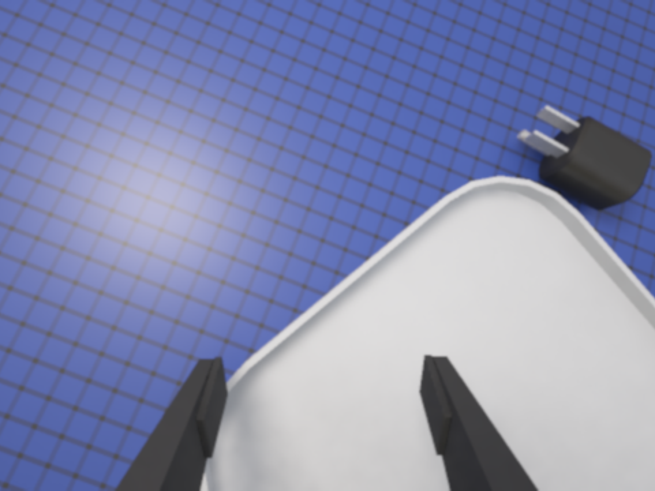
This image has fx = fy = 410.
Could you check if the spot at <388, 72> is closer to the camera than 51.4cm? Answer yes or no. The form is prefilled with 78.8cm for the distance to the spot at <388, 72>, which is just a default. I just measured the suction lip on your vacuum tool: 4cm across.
yes
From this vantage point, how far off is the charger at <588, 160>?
about 16.6cm
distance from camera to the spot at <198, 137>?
about 17.3cm
